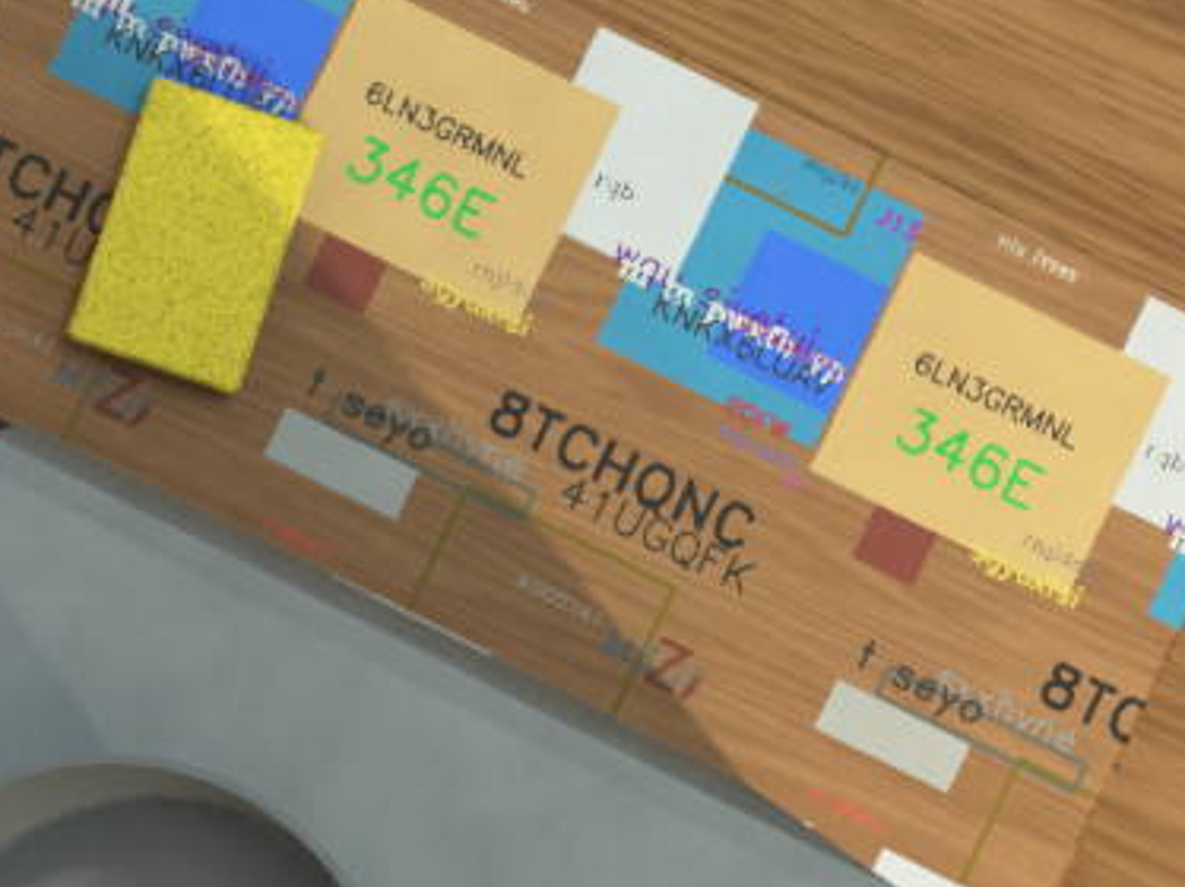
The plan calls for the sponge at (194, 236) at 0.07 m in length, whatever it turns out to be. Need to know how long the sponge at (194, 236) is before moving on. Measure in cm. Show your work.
Depth ≈ 219.9 cm
Edge pixels: (151, 366), (238, 104)
Size in the image = √((238 − 151)² + (366 − 104)²) = 276 px
Focal length ≈ 5740 px
Real size = depth × size in the image / focal length = 219.9 × 276 / 5740 = 10.6 cm
